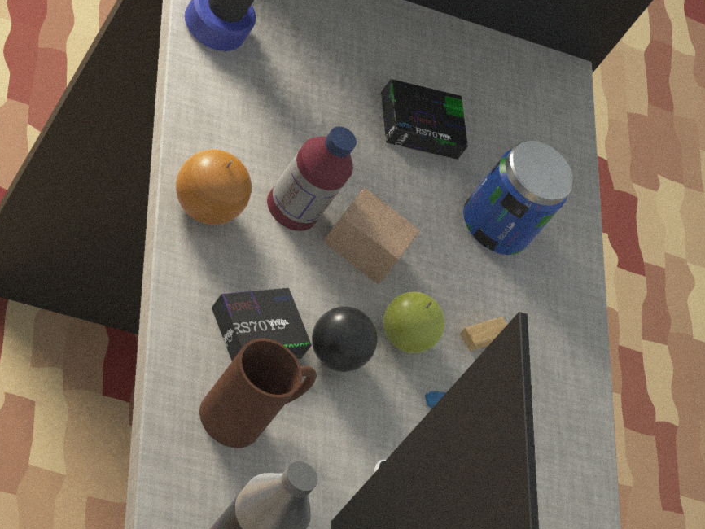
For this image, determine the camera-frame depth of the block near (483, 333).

Around 2.69 meters.

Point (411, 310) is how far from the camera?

Around 2.6 meters.

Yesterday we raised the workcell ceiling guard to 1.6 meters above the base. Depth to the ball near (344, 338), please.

Around 2.54 meters.

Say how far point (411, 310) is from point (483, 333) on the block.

Around 0.12 meters.

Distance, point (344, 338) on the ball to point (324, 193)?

Around 0.17 meters.

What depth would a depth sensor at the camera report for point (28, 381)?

Around 3.36 meters.

